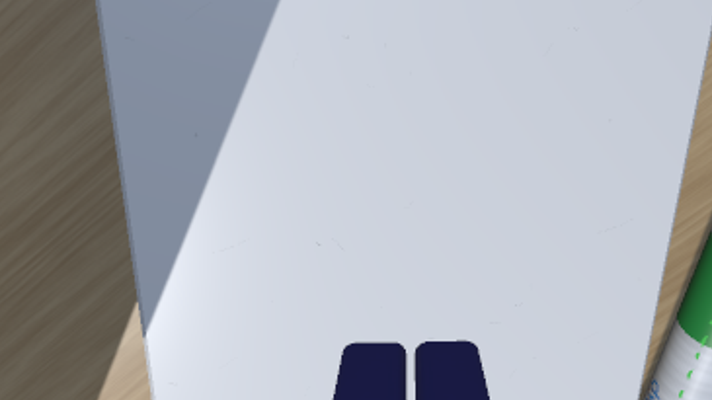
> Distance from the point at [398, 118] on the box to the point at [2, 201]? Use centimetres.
9.5 centimeters
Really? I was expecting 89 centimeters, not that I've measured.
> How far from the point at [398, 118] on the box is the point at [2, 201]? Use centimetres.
9.5 centimeters
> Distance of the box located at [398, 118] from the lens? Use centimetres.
15.7 centimeters
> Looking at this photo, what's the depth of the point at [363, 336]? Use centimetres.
18 centimeters
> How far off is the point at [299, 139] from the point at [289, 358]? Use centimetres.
4.6 centimeters
